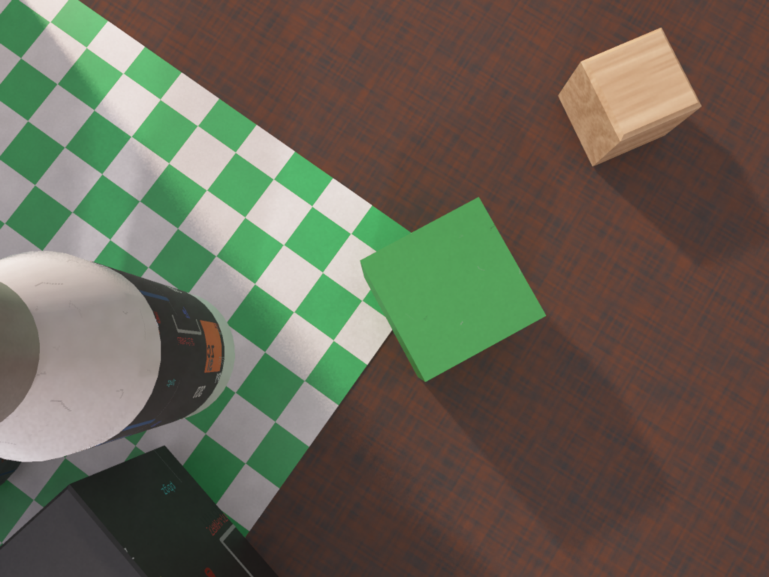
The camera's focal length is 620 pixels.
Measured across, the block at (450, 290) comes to 1.7 inches.
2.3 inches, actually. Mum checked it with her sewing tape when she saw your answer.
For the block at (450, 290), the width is 2.3 inches.
